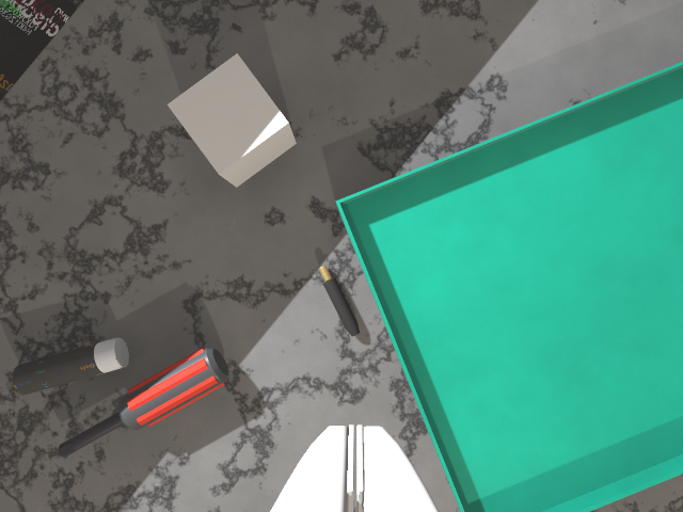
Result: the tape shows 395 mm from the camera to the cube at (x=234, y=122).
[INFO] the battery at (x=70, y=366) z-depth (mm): 433
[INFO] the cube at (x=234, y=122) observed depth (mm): 395
